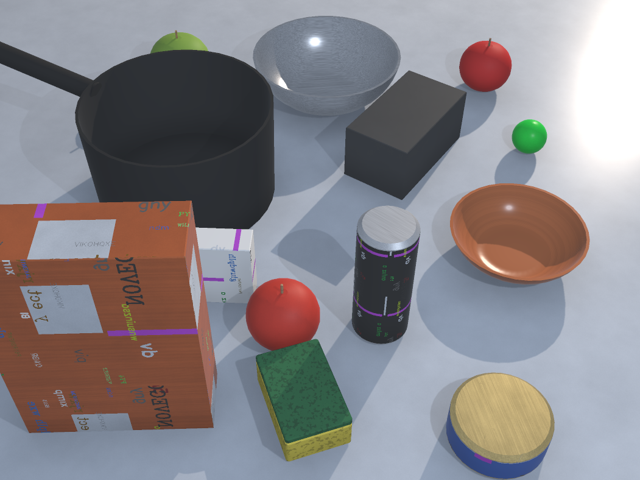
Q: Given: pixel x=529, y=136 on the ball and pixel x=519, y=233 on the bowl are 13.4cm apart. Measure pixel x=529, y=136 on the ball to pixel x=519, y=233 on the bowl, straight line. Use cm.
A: 13.4
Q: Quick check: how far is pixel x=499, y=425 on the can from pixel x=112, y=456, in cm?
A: 31.8
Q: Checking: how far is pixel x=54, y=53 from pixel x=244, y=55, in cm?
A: 25.7
